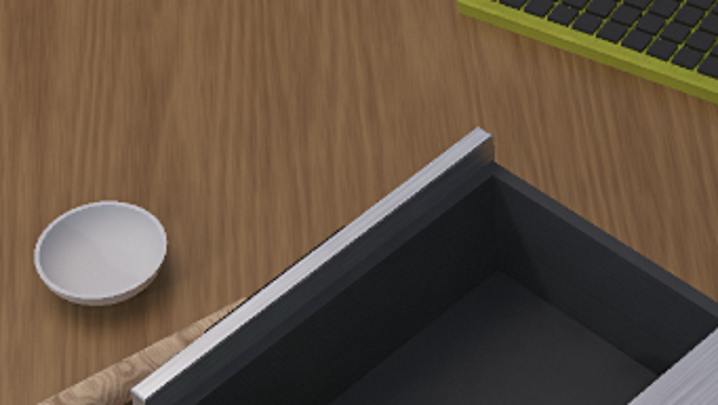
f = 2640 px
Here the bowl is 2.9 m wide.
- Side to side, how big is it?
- I think there's been a mix-up: it looks like 0.08 m, not 2.9 m.
